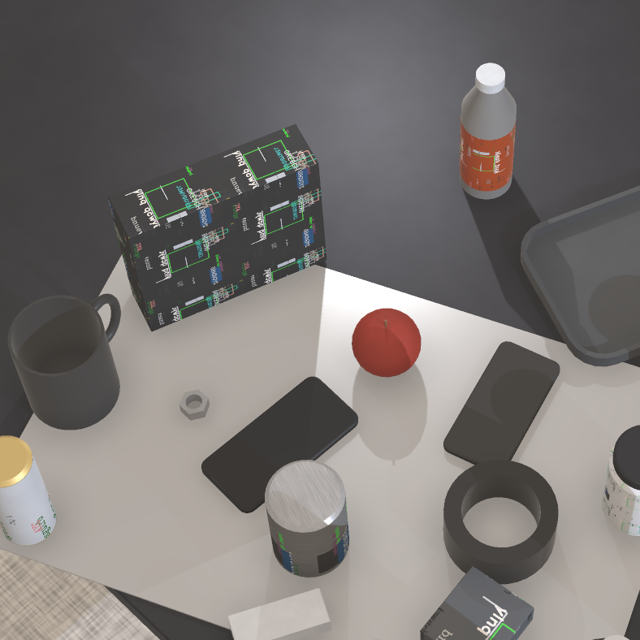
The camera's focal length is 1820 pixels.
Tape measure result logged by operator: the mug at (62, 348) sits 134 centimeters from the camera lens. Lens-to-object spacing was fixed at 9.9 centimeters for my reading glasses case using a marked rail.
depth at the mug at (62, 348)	134 centimeters
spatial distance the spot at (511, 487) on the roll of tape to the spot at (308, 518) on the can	16 centimeters
